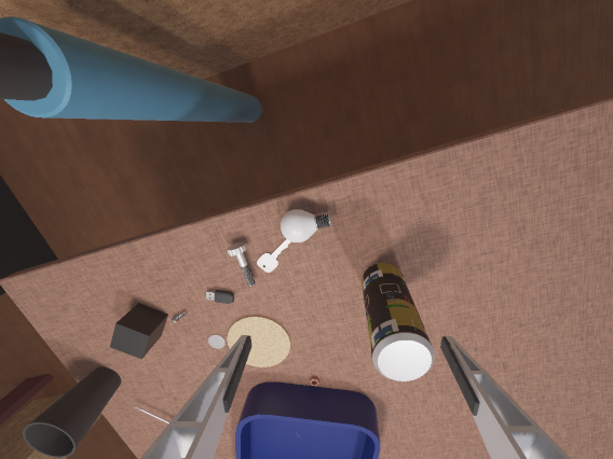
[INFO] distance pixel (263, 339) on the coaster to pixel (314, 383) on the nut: 10.7 centimetres
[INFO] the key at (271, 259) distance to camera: 36.1 centimetres
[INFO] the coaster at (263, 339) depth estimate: 40.8 centimetres
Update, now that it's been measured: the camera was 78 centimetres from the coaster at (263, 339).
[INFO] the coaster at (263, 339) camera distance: 78 centimetres
